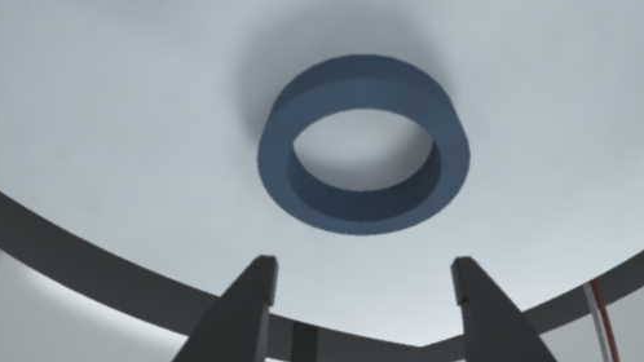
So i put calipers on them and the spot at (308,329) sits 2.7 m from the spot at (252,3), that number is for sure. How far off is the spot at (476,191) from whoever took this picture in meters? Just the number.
0.186

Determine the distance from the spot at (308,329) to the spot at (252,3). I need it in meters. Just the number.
2.7

